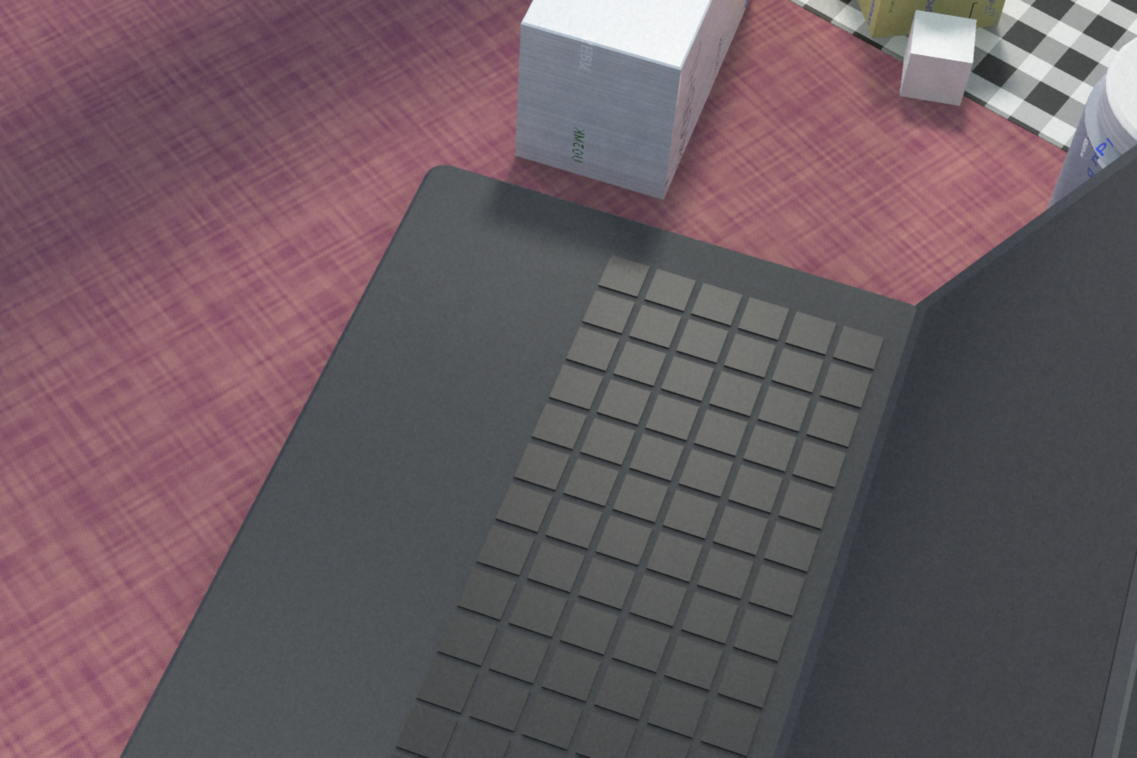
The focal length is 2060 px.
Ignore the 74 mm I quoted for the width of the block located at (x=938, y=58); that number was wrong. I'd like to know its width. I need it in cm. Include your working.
Distance ≈ 86.4 cm
Opposite edges: (904, 52), (972, 63)
Span in the image = √((972 − 904)² + (63 − 52)²) = 69 px
Physical span = distance × span in the image ÷ focal length = 86.4 × 69 ÷ 2060 = 2.9 cm
